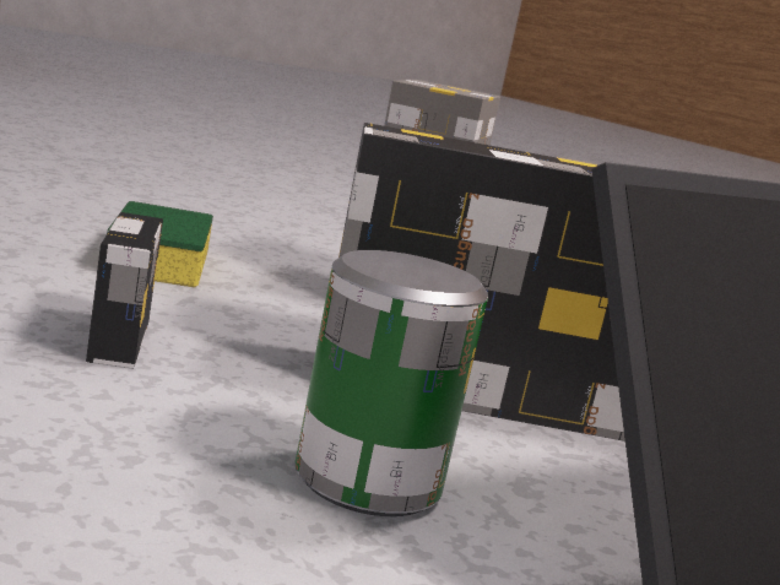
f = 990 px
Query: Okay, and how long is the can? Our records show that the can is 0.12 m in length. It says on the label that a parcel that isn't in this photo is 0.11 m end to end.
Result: 0.12 m.
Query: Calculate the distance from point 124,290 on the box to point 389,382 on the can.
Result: 0.188 m.
